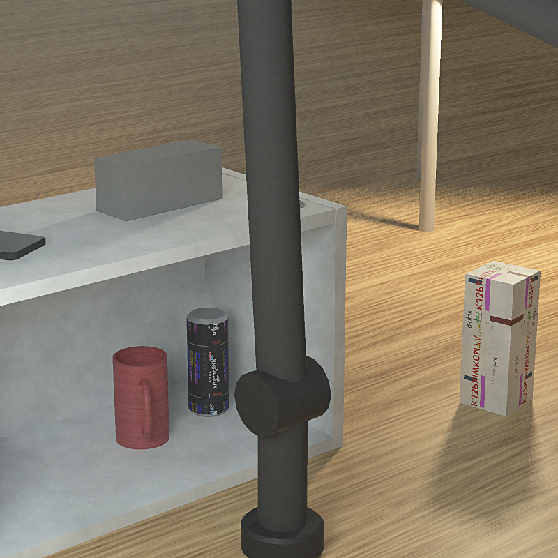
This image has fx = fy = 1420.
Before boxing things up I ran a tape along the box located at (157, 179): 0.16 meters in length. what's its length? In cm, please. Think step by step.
Physical span: about 16.0 cm, as given
There's nothing to calculate: the length is 16.0 cm.
